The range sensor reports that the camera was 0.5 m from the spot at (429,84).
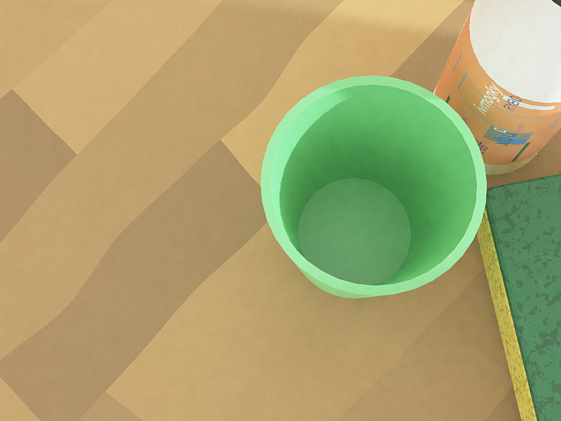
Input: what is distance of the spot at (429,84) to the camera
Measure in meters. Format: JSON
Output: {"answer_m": 0.5}
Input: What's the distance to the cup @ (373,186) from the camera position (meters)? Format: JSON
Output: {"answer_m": 0.485}
